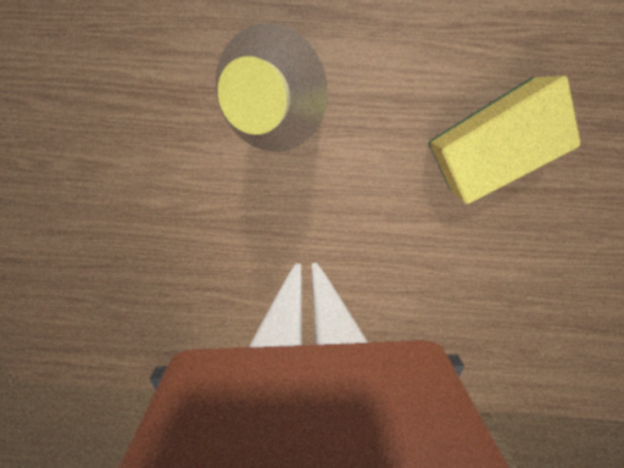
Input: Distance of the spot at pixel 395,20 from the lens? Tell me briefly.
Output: Approximately 22.3 cm.
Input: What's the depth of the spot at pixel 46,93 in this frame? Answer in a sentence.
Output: That's 26.2 cm.
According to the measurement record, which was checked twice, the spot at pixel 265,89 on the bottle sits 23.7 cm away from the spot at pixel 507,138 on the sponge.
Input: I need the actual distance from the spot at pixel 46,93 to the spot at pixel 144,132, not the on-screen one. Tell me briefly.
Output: Straight line: 10 cm.
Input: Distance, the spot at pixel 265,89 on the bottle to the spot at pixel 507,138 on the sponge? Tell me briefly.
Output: 23.7 cm
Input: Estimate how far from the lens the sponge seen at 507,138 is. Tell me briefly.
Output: Depth: 23.9 cm.
